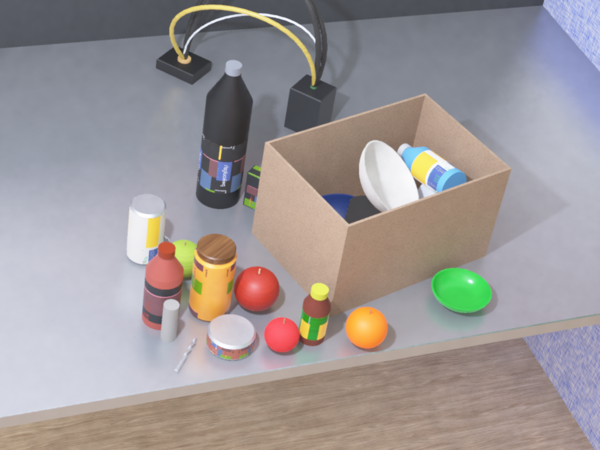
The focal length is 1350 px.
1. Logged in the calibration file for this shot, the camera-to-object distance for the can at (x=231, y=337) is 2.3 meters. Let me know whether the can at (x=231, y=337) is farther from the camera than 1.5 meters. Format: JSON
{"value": true}
